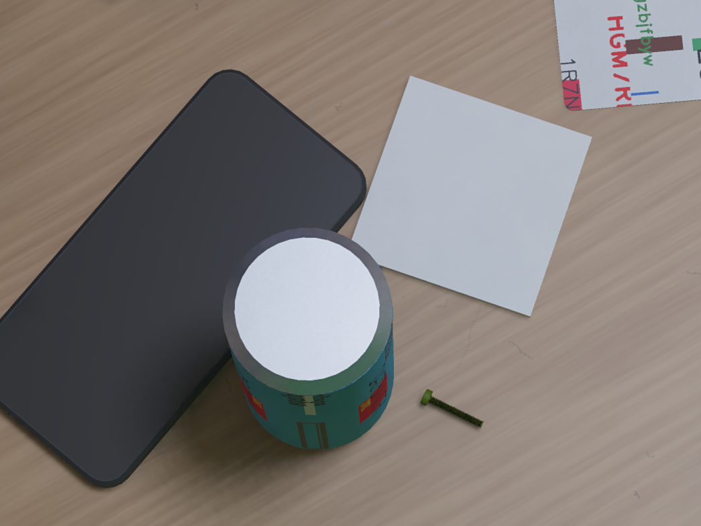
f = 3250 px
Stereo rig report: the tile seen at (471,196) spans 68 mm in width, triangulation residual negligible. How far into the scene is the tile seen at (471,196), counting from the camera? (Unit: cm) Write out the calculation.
Physical span = 6.8 cm (given)
Endpoints: (379, 164), (560, 227)
Apparent span = √((560 − 379)² + (227 − 164)²) = 192 px
Depth = focal length × physical span ÷ apparent span = 3250 × 6.8 ÷ 192 = 115.1 cm
